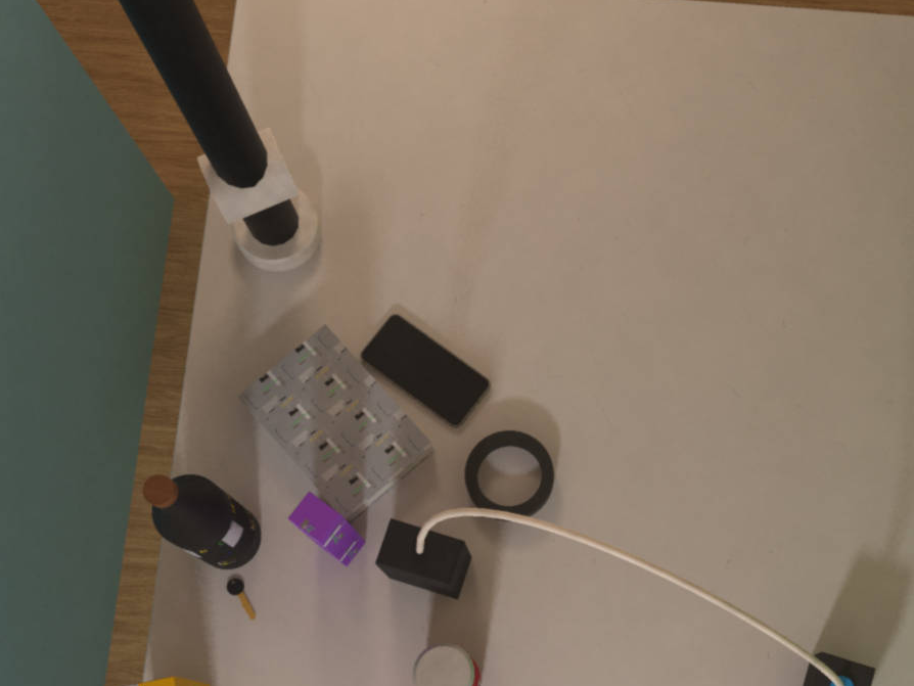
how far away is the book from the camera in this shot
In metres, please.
1.72m
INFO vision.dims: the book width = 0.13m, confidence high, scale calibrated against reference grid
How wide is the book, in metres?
0.13m
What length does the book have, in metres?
0.2m
